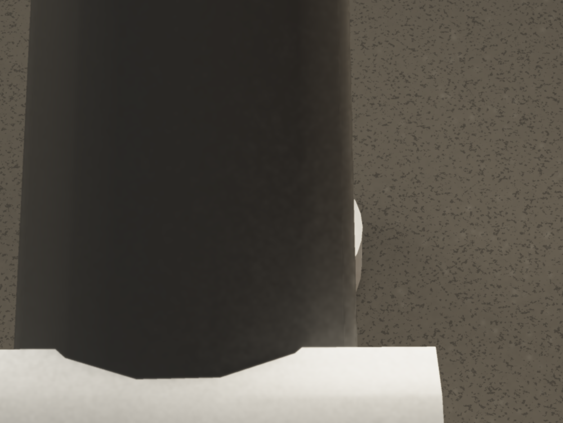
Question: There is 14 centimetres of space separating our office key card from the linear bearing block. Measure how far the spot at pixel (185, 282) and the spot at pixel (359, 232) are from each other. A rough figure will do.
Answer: 67 centimetres

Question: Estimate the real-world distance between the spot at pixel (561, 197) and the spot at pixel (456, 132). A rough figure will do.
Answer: 7 centimetres

